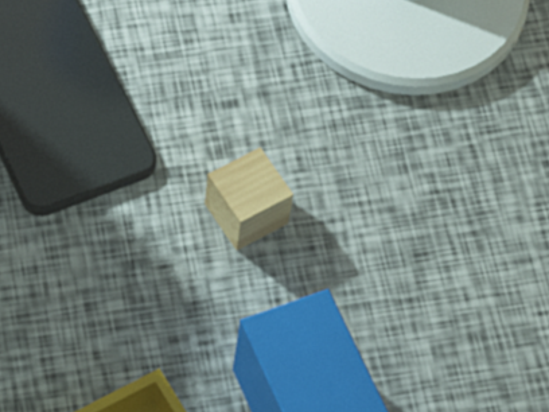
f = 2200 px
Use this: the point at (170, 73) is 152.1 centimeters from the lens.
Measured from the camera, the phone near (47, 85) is 149.5 centimeters away.
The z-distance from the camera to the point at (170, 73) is 152.1 centimeters.
